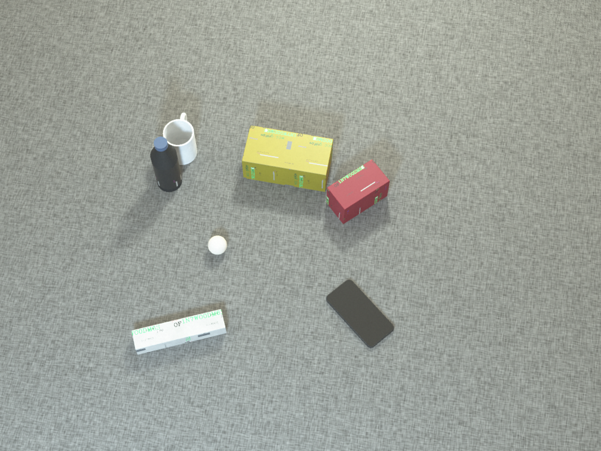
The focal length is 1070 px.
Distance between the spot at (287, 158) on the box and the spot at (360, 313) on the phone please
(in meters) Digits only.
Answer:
0.39
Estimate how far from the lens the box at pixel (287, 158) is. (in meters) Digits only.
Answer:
2.43
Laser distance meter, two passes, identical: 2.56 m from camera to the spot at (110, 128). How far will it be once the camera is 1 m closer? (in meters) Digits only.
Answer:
1.56
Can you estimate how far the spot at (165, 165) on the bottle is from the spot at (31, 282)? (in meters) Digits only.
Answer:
0.4
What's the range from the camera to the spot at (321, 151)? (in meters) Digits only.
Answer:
2.44
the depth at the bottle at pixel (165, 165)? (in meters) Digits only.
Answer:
2.37
